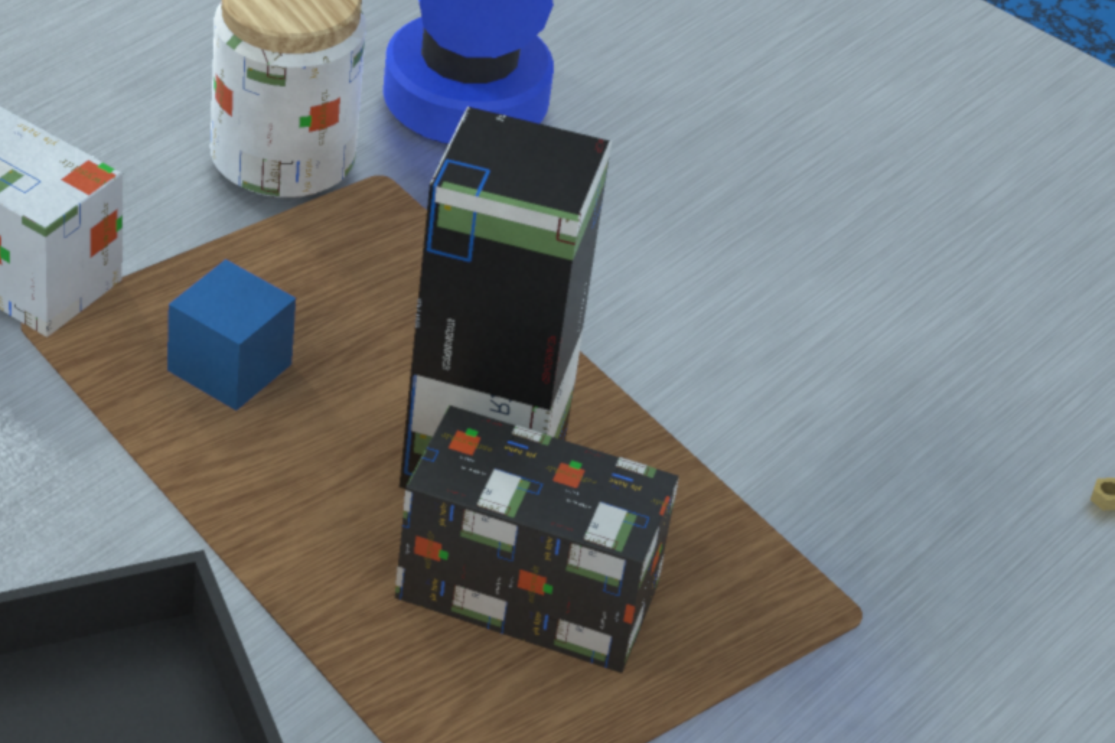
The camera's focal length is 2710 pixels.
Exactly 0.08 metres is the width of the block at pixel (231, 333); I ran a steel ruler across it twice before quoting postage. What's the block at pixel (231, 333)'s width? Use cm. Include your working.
Physical span = 8.0 cm (as stated)
There's nothing to calculate: the width is 8.0 cm.
